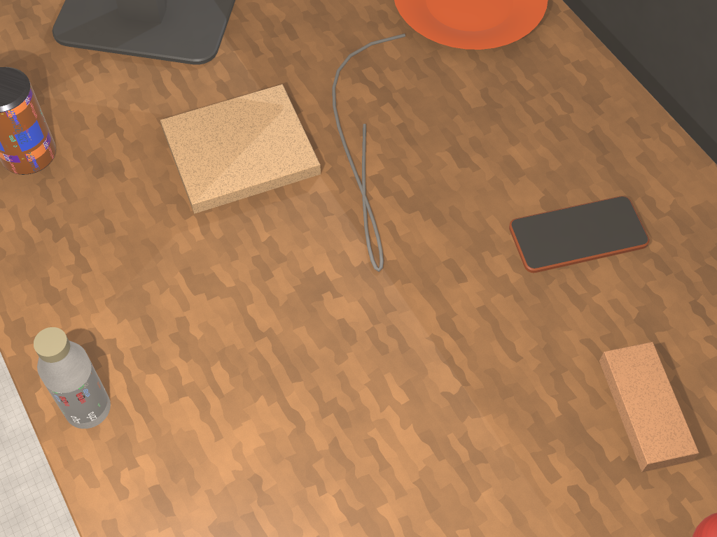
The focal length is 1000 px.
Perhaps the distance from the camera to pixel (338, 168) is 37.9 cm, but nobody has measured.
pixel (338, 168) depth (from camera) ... 120.2 cm.
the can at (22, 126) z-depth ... 112.4 cm.
